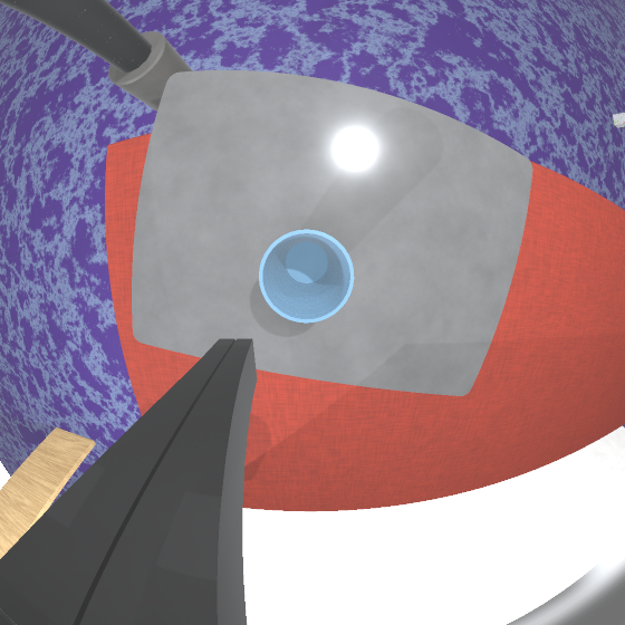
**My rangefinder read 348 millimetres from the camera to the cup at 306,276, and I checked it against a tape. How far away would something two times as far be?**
That comes to 696 millimetres.

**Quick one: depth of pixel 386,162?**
That's 308 millimetres.

